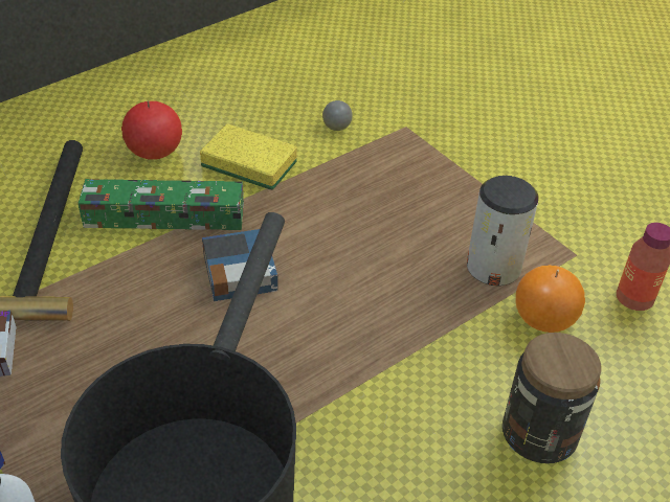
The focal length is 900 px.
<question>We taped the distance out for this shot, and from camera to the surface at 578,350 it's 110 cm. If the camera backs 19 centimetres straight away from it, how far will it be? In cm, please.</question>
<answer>129 centimetres</answer>
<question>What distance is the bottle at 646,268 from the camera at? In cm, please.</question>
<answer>130.4 centimetres</answer>
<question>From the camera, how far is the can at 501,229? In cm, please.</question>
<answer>130.5 centimetres</answer>
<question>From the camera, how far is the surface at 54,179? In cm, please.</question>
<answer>149.8 centimetres</answer>
